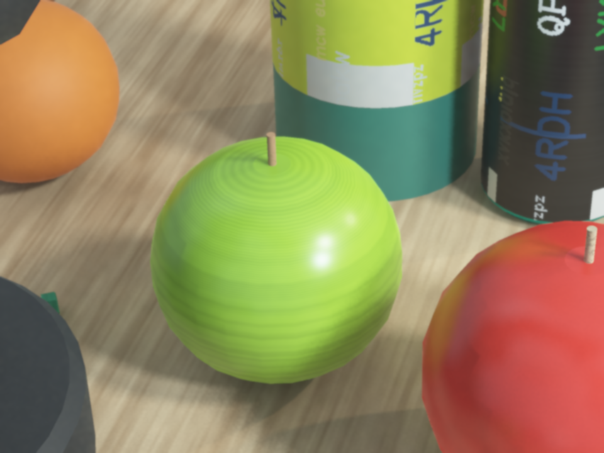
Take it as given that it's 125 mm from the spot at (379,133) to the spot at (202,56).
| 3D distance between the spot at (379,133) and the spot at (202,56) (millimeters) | 125 |
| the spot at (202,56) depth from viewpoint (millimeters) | 601 |
